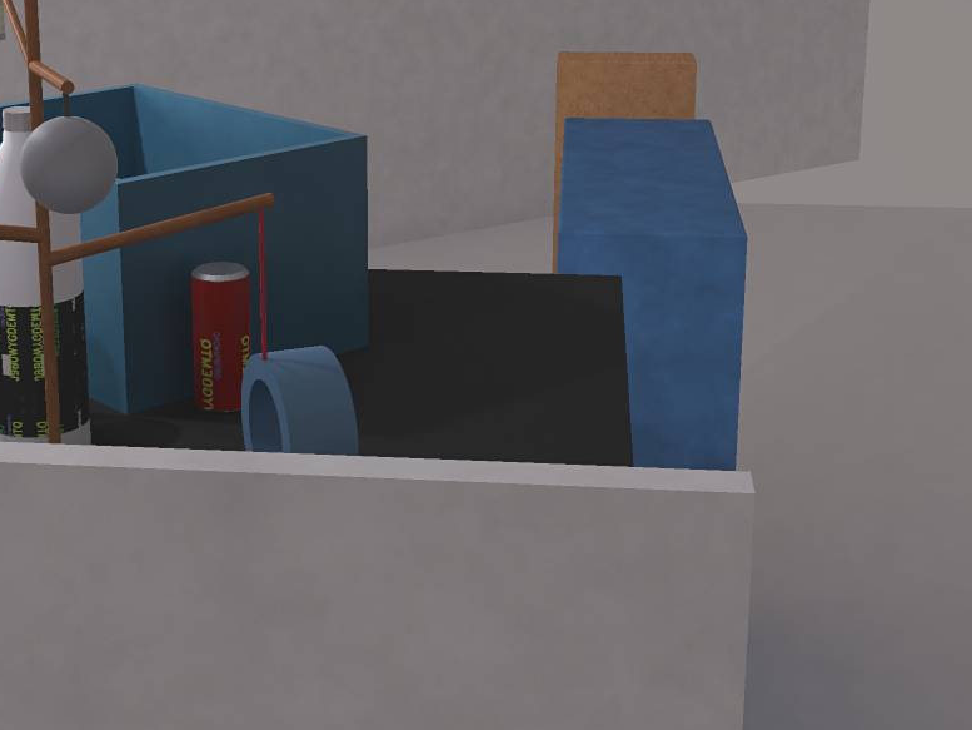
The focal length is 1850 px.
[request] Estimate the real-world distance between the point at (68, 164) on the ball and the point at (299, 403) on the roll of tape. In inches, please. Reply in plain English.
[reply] 10.7 inches or so.
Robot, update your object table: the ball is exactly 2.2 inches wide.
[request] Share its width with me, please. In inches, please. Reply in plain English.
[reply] 2.2 inches, as you mentioned.
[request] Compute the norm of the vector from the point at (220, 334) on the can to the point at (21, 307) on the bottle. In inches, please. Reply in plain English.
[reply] 9.2 inches
